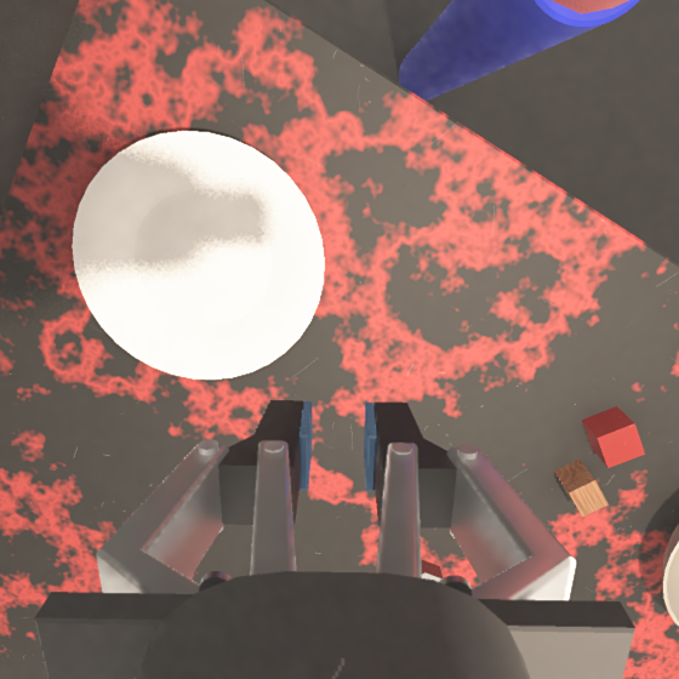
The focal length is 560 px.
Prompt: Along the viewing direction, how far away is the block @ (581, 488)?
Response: 461 millimeters

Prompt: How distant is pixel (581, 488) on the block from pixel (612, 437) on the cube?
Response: 50 millimeters

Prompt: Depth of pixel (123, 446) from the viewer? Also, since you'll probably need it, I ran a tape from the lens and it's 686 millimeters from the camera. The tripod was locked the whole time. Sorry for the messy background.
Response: 686 millimeters

